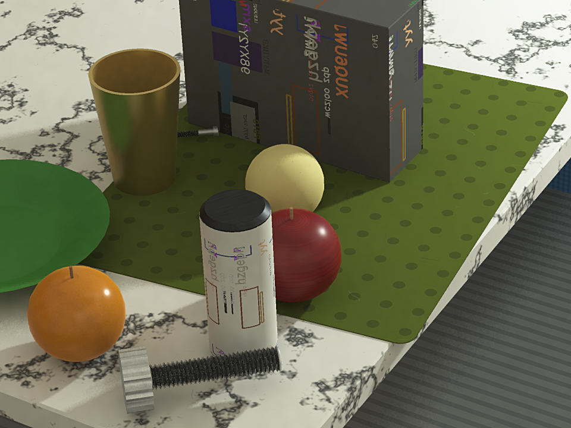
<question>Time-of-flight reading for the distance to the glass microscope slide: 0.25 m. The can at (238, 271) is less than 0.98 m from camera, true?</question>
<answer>no</answer>
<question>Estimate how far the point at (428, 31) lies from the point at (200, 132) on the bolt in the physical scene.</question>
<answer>0.29 m</answer>
